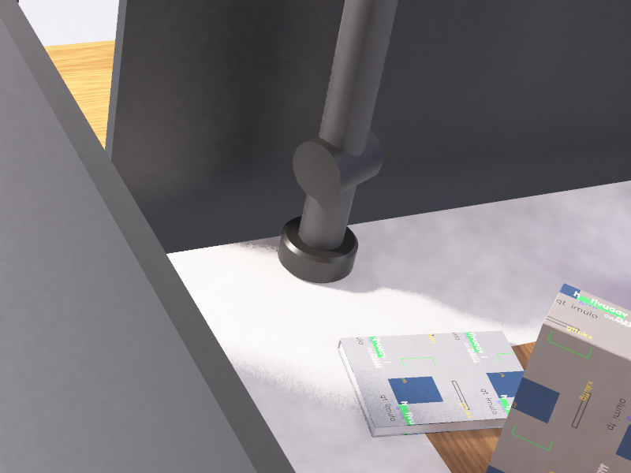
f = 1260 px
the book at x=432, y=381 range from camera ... 1235 mm
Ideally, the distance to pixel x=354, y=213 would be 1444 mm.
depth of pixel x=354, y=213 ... 1534 mm
